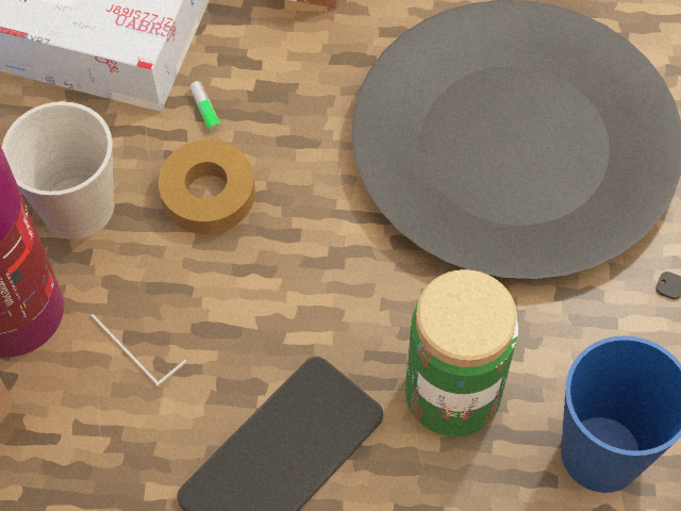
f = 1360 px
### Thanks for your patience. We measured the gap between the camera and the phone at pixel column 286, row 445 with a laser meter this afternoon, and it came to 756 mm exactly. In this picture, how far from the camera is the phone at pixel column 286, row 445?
Based on your figure, 756 mm.

